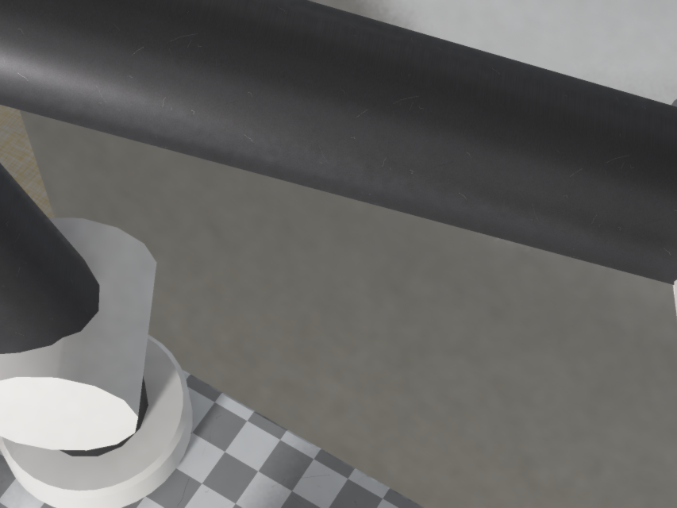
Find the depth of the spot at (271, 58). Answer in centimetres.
~55.9 centimeters.
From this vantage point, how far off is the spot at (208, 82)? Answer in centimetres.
~55.7 centimeters.
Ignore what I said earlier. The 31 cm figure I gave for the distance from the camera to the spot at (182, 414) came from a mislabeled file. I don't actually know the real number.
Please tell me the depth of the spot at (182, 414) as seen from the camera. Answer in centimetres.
~94.7 centimeters.
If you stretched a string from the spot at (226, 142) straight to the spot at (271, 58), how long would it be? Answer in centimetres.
~4.2 centimeters.
